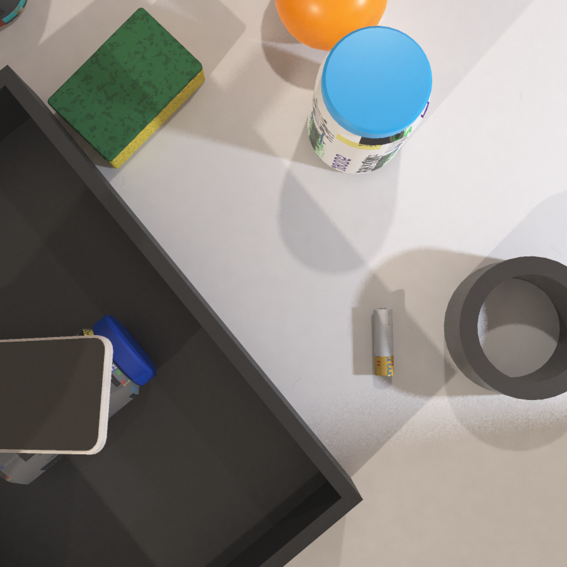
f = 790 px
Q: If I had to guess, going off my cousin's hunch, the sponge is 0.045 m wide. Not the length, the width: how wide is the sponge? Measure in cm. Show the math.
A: Depth ≈ 58.9 cm
Edge pixels: (94, 53), (163, 122)
Size in pixels = √((163 − 94)² + (122 − 53)²) = 98 px
Physical size = depth × size in pixels / focal length = 58.9 × 98 / 790 = 7.3 cm
